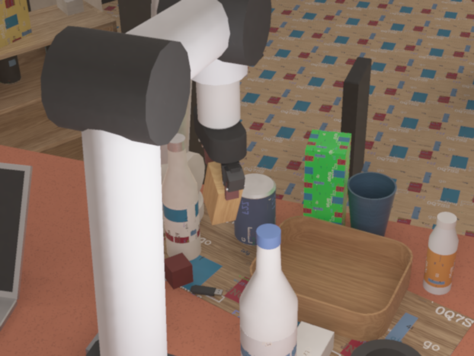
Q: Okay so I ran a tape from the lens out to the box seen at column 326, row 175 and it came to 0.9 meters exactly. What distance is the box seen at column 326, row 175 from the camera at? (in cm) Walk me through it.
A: Depth ≈ 90.0 cm (as stated)
So the depth is 90.0 cm.
